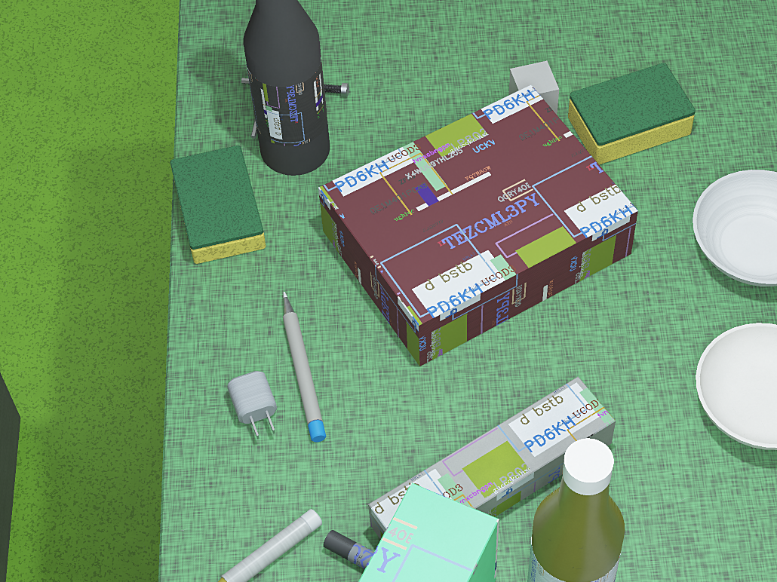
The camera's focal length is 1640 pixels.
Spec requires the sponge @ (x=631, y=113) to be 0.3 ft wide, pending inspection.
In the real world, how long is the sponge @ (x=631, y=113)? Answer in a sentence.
It comes to about 0.3 ft.
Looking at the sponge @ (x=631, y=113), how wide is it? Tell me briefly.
Around 0.2 ft, I'd say.
